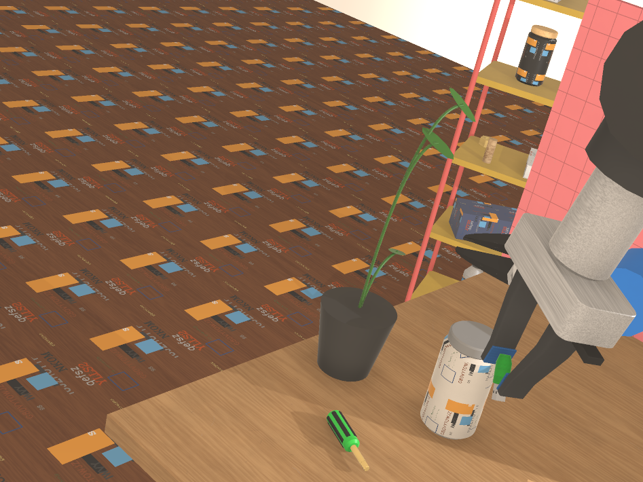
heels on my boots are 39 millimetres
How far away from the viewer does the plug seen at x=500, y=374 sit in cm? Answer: Around 67.1 cm.
